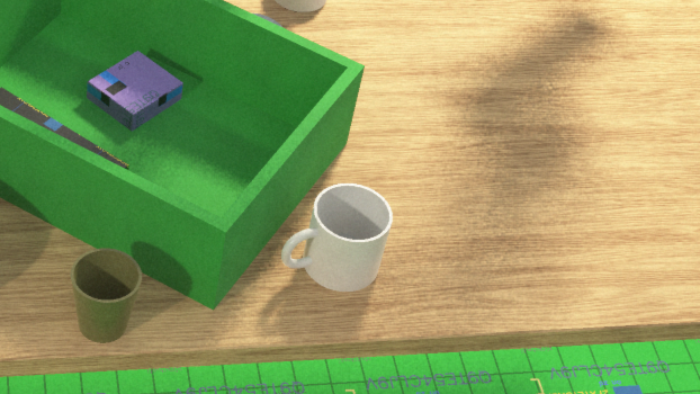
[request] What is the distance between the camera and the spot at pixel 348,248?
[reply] 5.1 ft
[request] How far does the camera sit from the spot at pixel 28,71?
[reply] 5.8 ft
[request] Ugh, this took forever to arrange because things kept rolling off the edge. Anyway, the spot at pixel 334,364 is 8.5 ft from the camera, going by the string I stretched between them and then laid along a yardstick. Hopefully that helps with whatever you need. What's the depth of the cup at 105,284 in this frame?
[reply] 5 ft
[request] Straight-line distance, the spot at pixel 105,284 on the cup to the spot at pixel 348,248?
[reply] 0.8 ft
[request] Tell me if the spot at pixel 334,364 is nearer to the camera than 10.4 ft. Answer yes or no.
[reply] yes
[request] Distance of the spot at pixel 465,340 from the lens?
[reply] 5.3 ft
